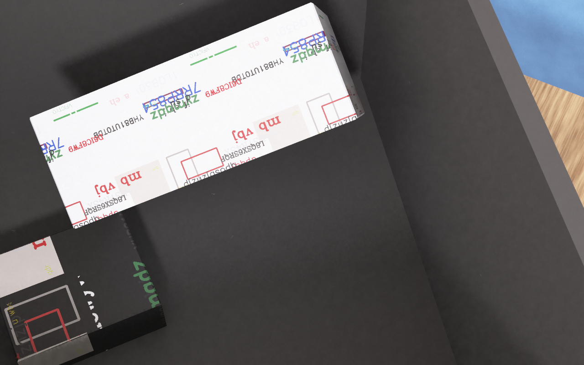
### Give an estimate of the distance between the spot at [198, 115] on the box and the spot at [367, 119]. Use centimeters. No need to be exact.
My estimate is 19 centimeters.

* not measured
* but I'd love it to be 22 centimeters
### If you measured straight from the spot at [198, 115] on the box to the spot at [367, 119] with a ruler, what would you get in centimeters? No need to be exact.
They're about 19 centimeters apart.

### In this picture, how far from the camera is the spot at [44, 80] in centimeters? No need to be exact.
The depth is 64 centimeters.

